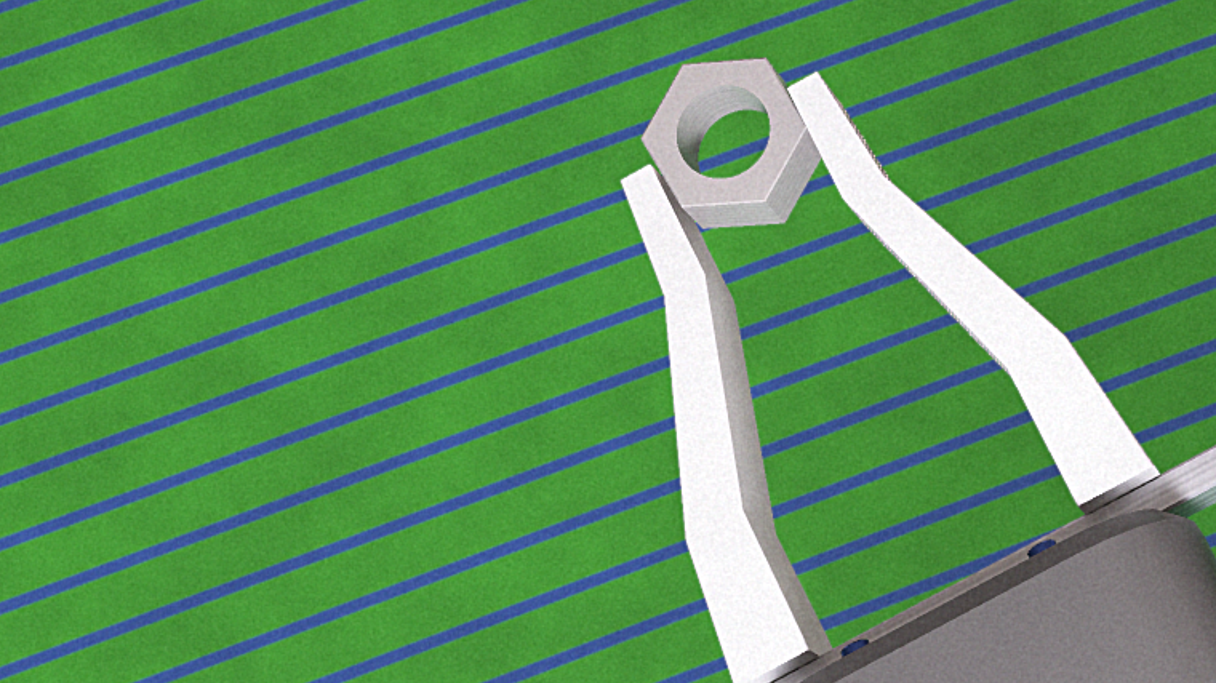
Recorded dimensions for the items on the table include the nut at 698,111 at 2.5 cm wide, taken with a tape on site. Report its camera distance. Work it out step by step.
Actual span = 2.5 cm (given)
Opposite edges: (668, 182), (796, 106)
Apparent span = sqrt((796 - 668)**2 + (182 - 106)**2) = 149 px
Focal length ~ 3220 px
Distance = focal length * actual span / apparent span = 3220 * 2.5 / 149 = 54.0 cm
